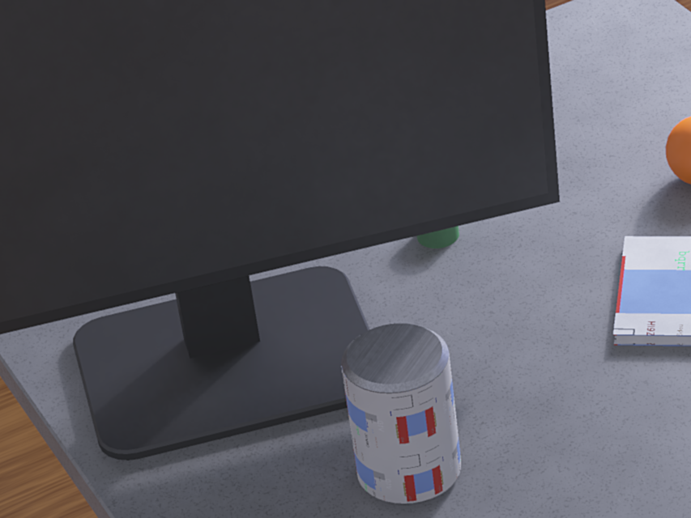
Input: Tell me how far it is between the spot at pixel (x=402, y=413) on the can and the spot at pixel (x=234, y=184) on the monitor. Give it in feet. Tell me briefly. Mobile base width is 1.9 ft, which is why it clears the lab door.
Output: 0.7 ft
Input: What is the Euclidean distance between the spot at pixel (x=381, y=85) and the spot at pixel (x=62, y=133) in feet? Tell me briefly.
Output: Just about 0.8 ft.
